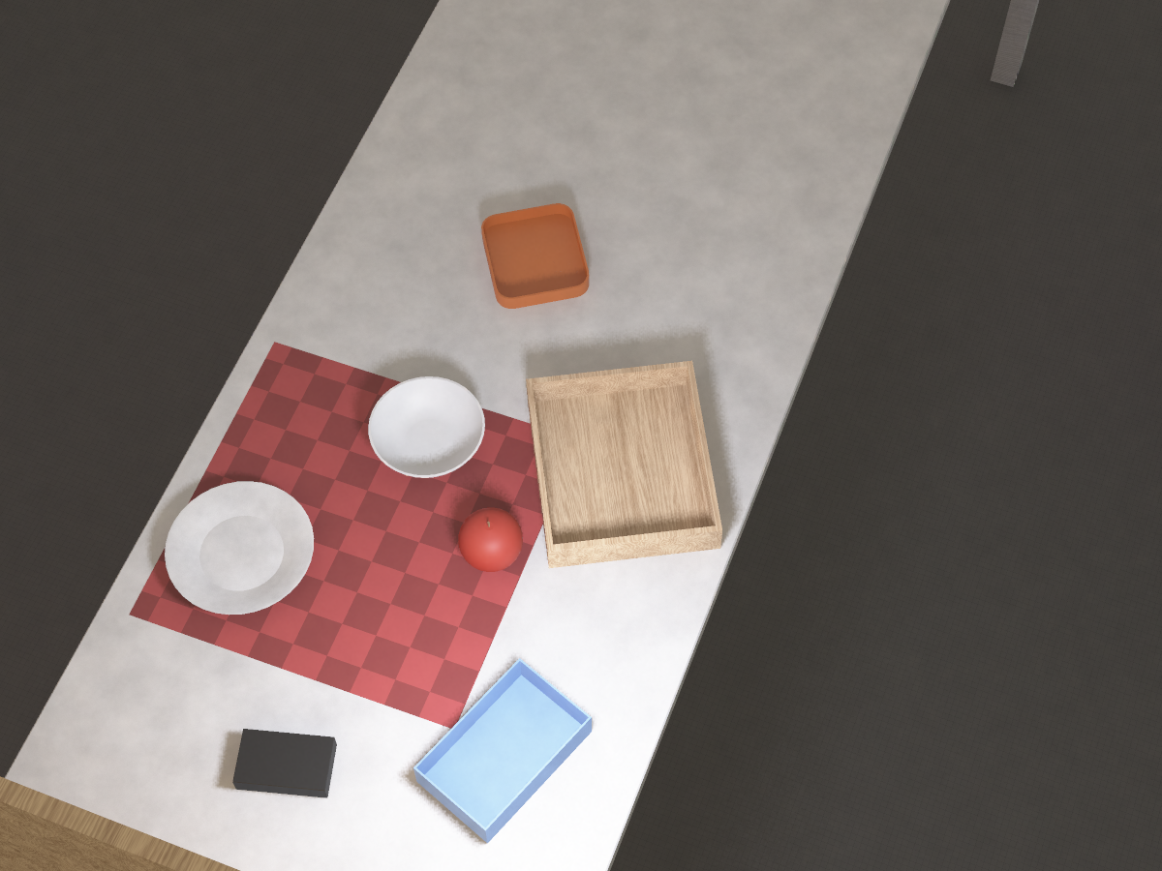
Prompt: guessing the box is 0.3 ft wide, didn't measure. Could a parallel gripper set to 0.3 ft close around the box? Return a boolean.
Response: True

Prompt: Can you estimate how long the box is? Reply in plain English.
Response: Estimated 0.4 ft.

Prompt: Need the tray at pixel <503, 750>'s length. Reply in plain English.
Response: Roughly 0.6 ft.

